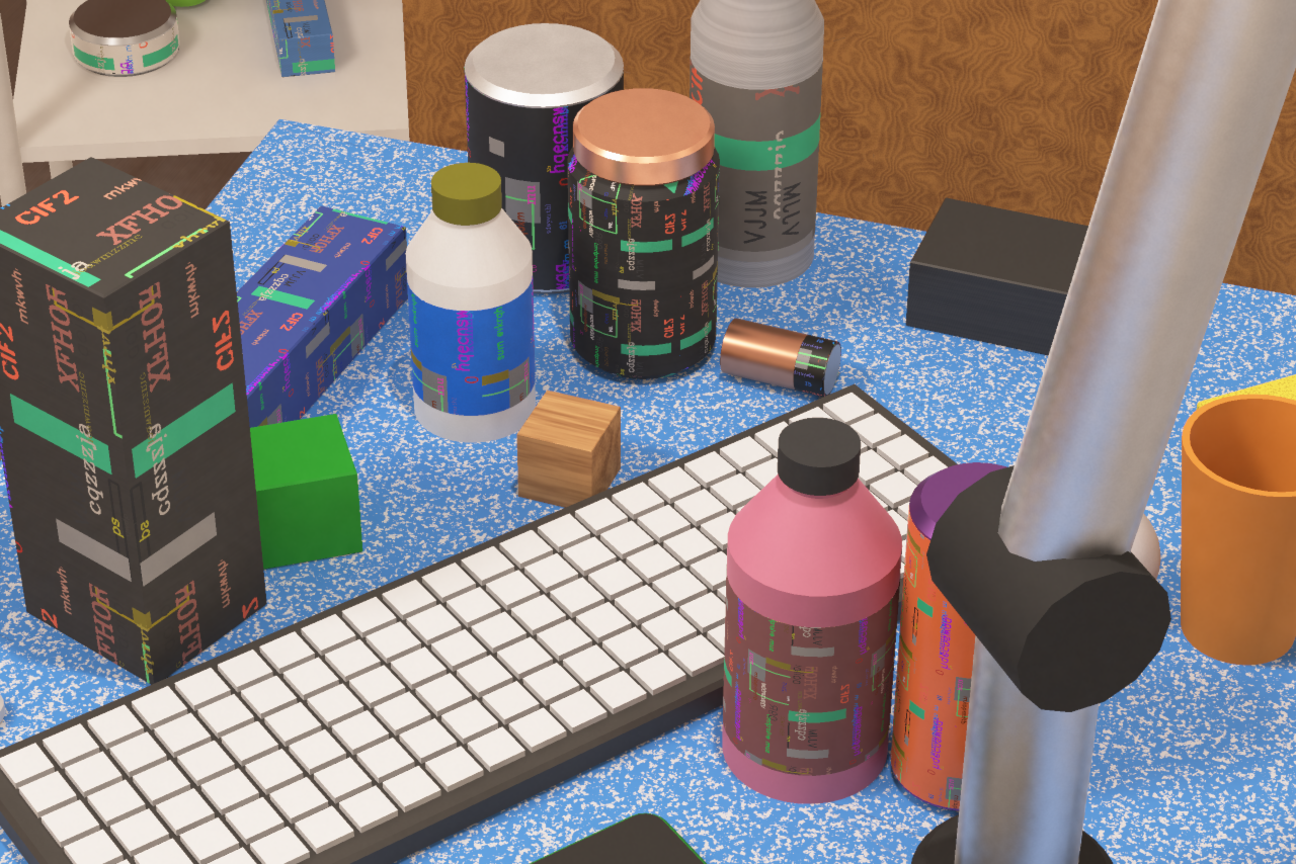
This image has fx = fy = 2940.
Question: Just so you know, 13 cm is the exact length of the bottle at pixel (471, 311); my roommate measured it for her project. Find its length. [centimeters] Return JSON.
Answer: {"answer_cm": 13}

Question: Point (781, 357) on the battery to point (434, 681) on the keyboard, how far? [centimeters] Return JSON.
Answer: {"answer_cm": 26.4}

